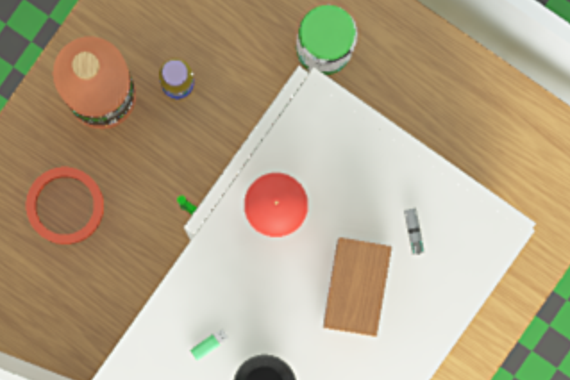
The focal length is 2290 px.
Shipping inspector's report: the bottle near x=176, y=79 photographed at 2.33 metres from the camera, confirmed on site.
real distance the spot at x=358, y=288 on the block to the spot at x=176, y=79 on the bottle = 0.42 metres
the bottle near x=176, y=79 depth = 2.33 metres
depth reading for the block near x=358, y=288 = 2.01 metres
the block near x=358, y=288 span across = 0.05 metres
